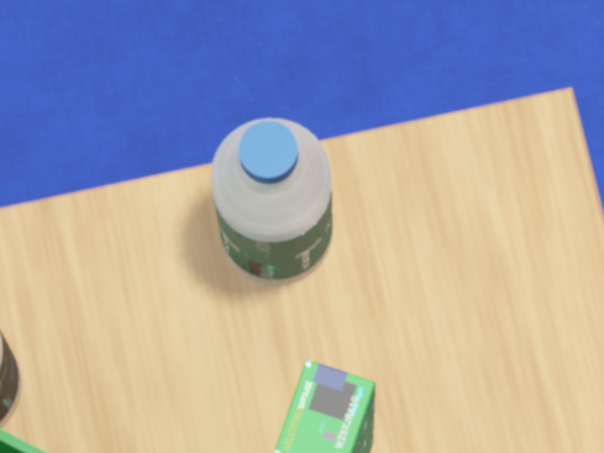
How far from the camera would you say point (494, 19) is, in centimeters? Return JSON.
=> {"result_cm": 252}
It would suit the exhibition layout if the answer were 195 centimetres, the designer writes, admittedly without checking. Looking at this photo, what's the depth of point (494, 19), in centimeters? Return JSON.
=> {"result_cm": 252}
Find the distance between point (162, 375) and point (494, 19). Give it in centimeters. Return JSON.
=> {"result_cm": 97}
